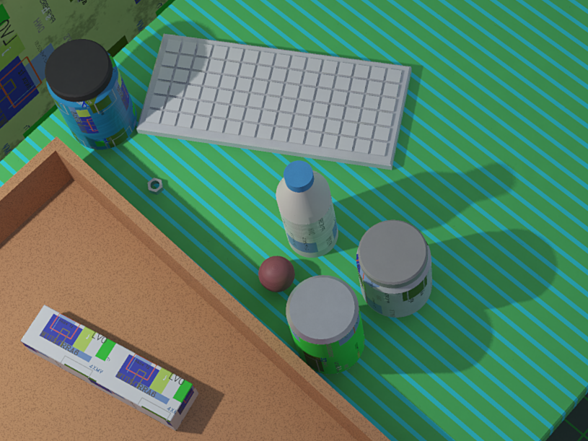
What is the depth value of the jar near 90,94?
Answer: Approx. 4.9 ft
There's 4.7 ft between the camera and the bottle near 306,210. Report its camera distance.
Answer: 4.7 ft
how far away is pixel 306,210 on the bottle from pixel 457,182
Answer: Approx. 0.7 ft
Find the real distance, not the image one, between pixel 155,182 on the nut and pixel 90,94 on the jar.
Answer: Approx. 0.5 ft
